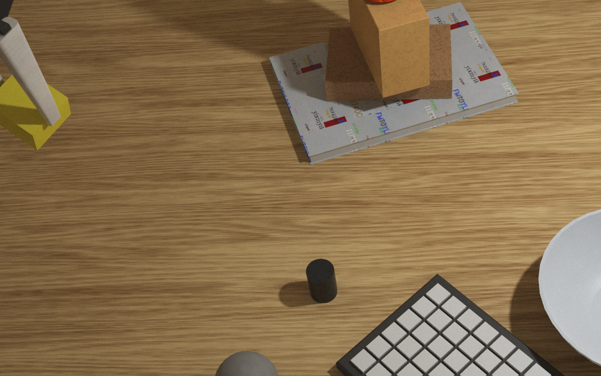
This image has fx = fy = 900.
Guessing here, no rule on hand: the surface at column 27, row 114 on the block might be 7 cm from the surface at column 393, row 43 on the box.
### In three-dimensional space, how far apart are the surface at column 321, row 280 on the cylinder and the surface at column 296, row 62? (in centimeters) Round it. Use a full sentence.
The Euclidean distance from the surface at column 321, row 280 on the cylinder to the surface at column 296, row 62 measures 31 cm.

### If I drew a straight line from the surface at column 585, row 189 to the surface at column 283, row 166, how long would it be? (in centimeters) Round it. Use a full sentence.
The direct distance between the surface at column 585, row 189 and the surface at column 283, row 166 works out to 31 cm.

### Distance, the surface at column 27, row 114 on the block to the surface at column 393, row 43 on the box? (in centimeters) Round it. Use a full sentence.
Measured in 3D, the distance from the surface at column 27, row 114 on the block to the surface at column 393, row 43 on the box is 35 cm.

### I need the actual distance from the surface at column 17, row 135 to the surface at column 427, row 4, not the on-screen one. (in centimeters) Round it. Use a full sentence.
The surface at column 17, row 135 and the surface at column 427, row 4 are 53 cm apart.

